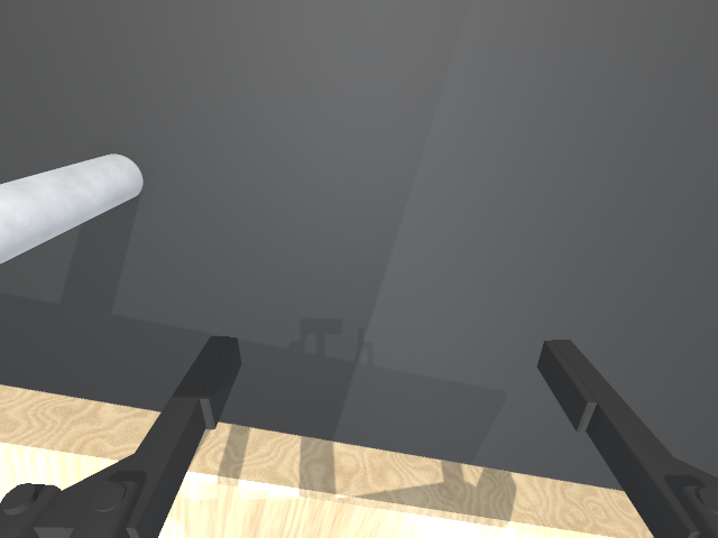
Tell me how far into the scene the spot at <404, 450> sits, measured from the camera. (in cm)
111.2 cm
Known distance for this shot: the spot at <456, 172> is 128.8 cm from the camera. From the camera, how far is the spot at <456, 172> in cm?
128.8 cm
